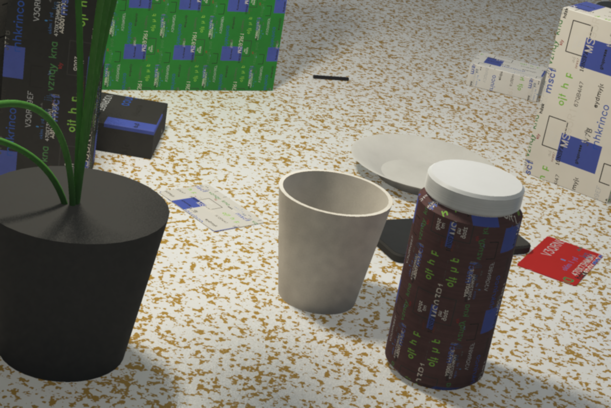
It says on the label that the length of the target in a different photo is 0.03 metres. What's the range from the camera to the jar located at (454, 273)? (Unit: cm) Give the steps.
Real span ≈ 15.8 cm
Opposite edges: (425, 386), (481, 162)
Span in the image = √((481 - 425)² + (386 - 162)²) = 231 px
Focal length ≈ 1240 px
Distance from the camera = focal length · real span / span in the image = 1240 · 15.8 / 231 = 84.8 cm
